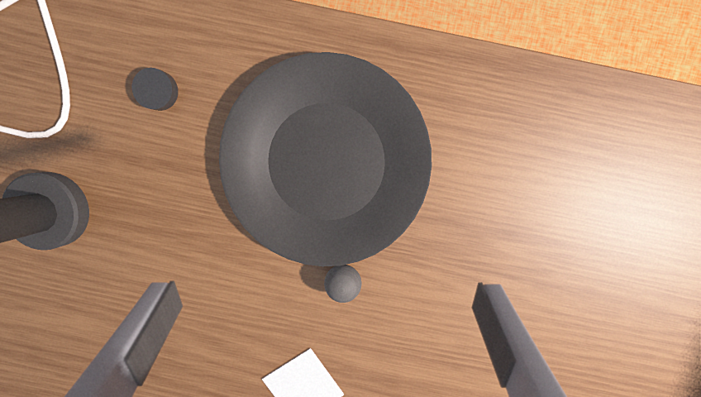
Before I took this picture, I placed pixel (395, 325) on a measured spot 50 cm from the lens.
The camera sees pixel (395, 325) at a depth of 50 cm.
